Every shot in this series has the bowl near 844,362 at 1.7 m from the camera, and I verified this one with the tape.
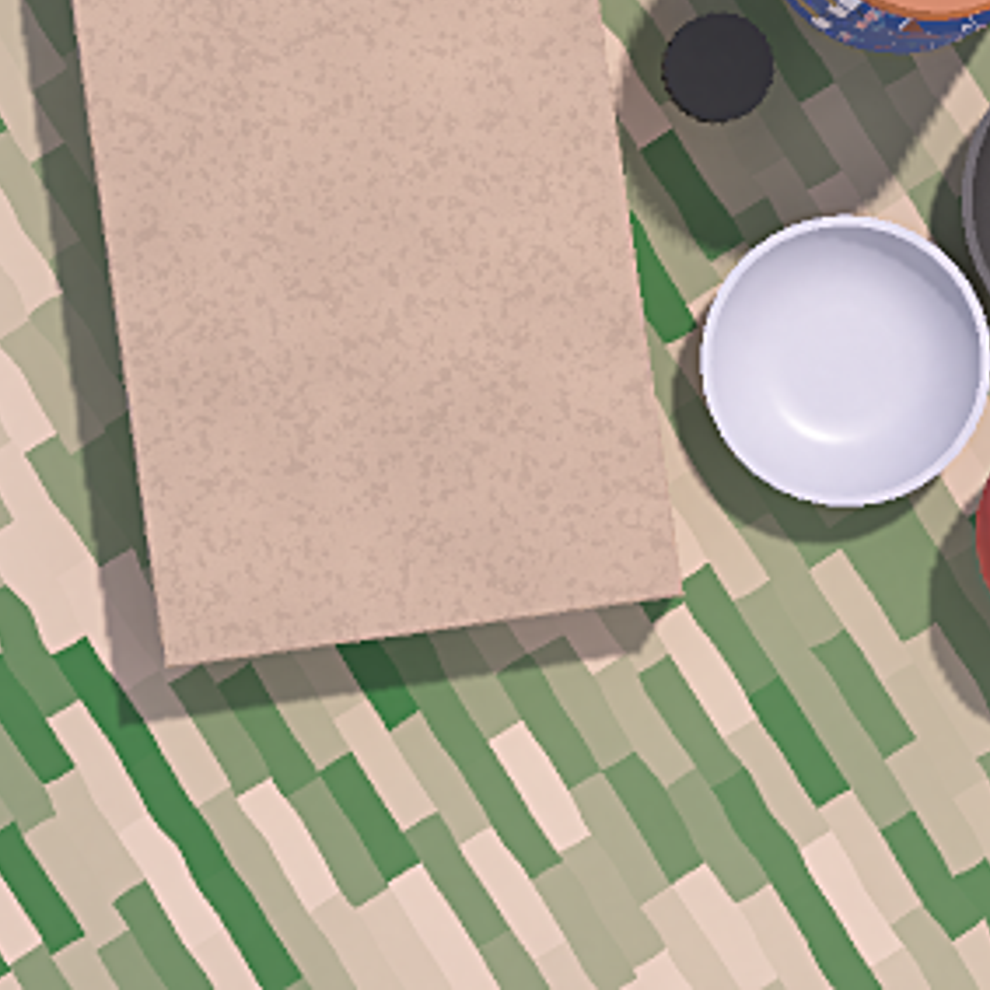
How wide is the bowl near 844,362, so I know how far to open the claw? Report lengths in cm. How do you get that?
Distance = 170.0 cm, as given
Endpoints: (701, 362), (988, 362)
Size in the image = 988 − 701 = 287 px
Focal length ≈ 7340 px
Real size = distance × size in the image ÷ focal length = 170.0 × 287 ÷ 7340 = 6.6 cm
